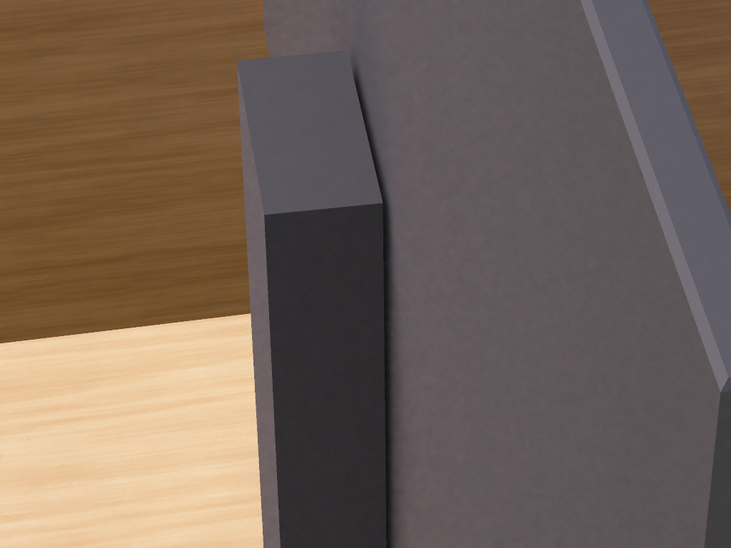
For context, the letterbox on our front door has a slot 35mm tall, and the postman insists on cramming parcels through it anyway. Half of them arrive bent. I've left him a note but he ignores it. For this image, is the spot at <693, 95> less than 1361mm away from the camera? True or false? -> true
